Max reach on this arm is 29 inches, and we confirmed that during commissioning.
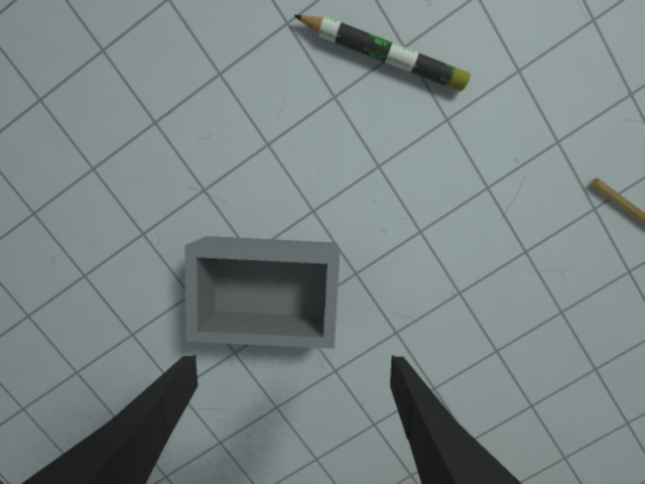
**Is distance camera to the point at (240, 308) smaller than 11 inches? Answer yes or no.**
yes

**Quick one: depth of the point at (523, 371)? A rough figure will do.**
Looks like 10 inches.

